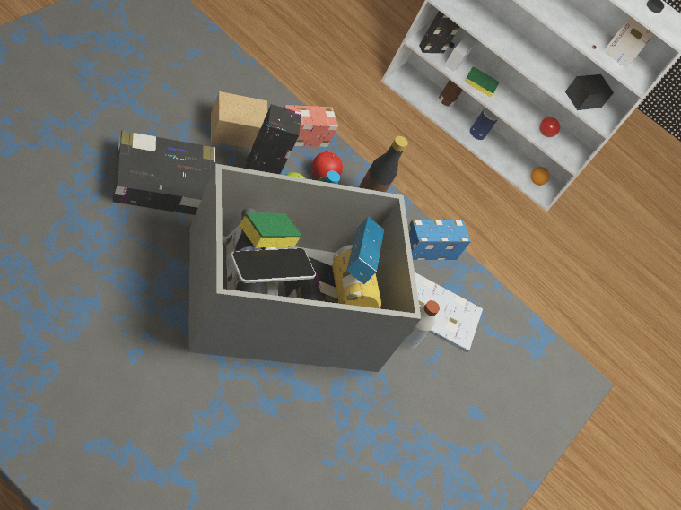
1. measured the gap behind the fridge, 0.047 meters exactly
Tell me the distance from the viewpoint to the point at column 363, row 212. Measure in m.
Roughly 2.1 meters
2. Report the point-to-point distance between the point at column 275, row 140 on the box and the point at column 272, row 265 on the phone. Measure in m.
Roughly 0.3 meters
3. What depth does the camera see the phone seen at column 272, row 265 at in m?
Roughly 1.9 meters
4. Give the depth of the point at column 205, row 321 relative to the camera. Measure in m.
Roughly 1.8 meters
